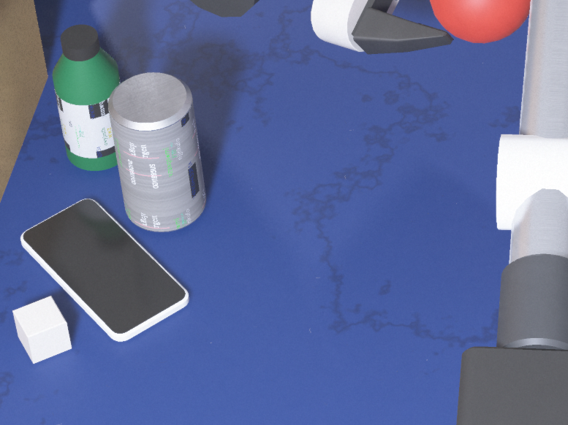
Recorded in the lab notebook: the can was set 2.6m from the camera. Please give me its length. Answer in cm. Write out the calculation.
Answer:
Distance from the camera = 260.0 cm (your figure)
Edge pixels: (145, 73), (171, 230)
Apparent size = √((171 − 145)² + (230 − 73)²) = 159 px
Focal length ≈ 2760 px
Actual size = distance from the camera × apparent size / focal length = 260.0 × 159 / 2760 = 15.0 cm
